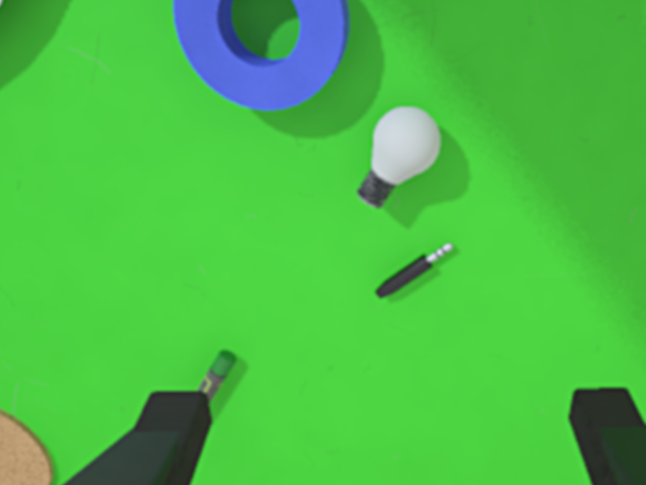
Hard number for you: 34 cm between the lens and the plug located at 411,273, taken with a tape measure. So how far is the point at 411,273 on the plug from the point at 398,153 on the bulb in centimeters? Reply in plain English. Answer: Straight line: 7.5 cm.
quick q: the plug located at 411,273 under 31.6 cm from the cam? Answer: no
